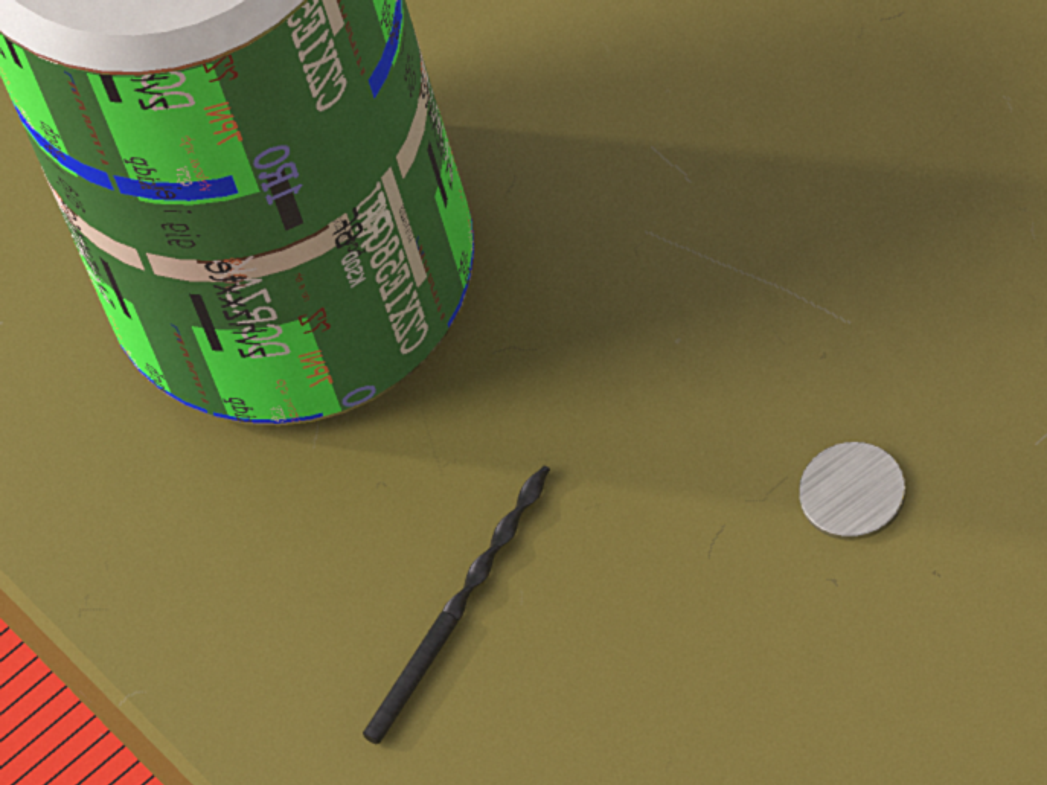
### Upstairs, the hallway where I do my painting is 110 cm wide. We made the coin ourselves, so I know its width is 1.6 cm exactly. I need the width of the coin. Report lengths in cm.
1.6 centimetres

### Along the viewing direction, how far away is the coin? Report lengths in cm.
79.1 centimetres

